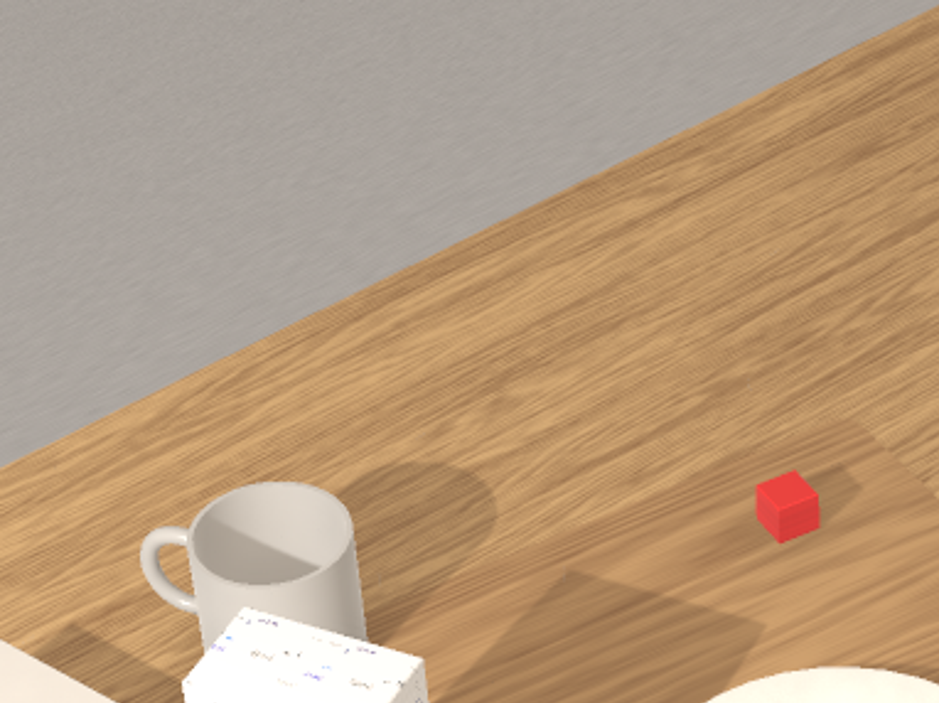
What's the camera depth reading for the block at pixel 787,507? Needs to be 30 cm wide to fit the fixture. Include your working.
True span ~ 3.7 cm
Edges: (757, 518), (817, 495)
Apparent span = sqrt((817 - 757)**2 + (518 - 495)**2) = 64 px
Focal length ~ 4020 px
Depth = focal length * true span / apparent span = 4020 * 3.7 / 64 = 232.4 cm
